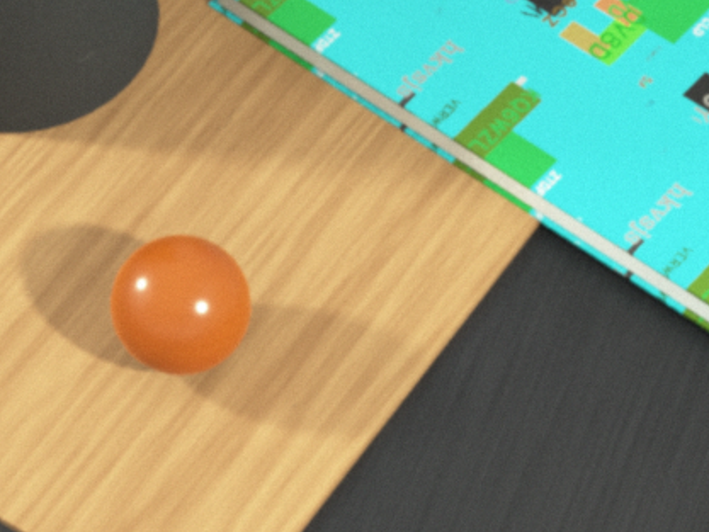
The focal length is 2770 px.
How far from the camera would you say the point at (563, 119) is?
63.8 cm.
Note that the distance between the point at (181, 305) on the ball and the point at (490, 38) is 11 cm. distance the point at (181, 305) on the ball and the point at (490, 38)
11 cm.
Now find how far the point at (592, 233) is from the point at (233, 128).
8.8 cm.
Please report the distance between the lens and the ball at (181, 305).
57.7 cm.
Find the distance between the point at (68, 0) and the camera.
60.8 cm.
